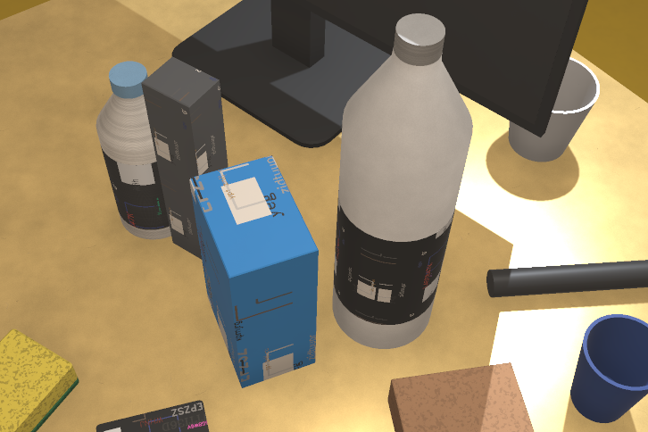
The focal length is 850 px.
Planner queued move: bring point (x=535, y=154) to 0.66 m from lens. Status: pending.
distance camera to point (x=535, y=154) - 0.856 m
